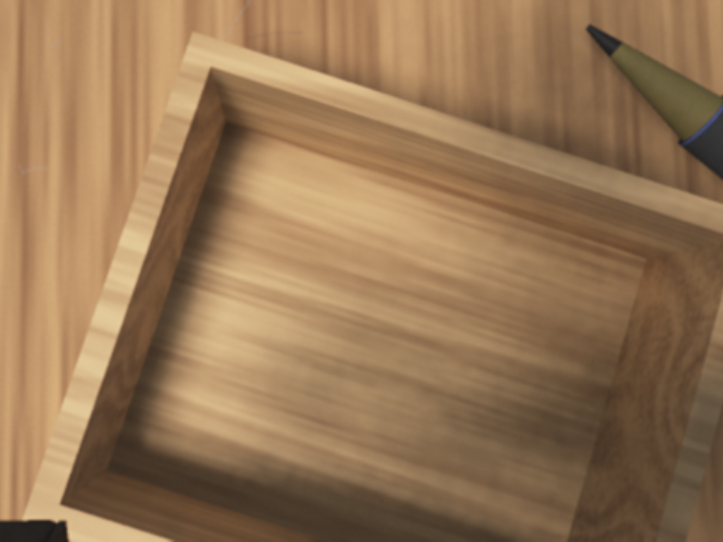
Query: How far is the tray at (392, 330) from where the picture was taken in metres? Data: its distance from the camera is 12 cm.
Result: 0.12 m
